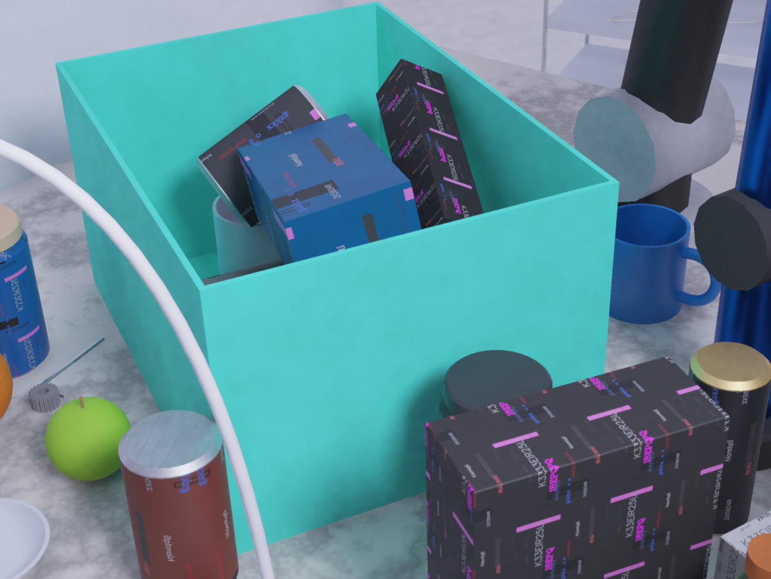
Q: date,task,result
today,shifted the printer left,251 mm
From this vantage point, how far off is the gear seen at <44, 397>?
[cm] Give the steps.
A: True size: about 2.3 cm
Endpoints: (30, 401), (59, 394)
Size in pixels = sqrt((59 - 30)^2 + (401 - 394)^2) = 30 px
Focal length: about 1290 px
Depth = focal length * true size / size in pixels = 1290 * 2.3 / 30 = 98.9 cm
